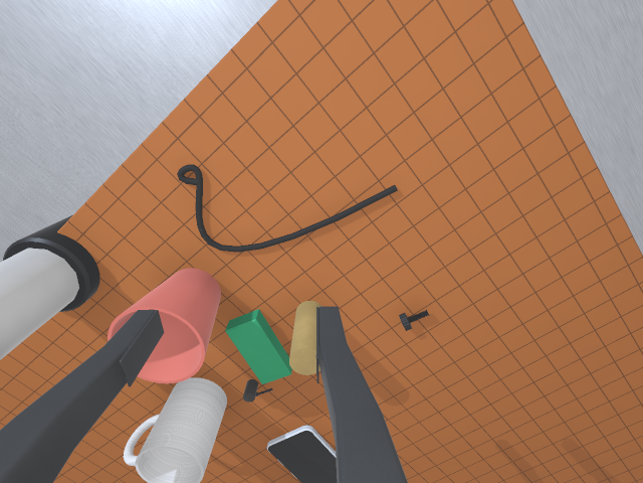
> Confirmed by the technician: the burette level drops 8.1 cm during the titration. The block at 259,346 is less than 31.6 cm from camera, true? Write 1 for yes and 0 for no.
0
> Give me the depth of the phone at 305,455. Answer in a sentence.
Along the camera's viewing axis, the phone at 305,455 is 47.7 cm out.
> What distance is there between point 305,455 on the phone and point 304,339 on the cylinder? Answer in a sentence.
The Euclidean distance from point 305,455 on the phone to point 304,339 on the cylinder measures 26.1 cm.
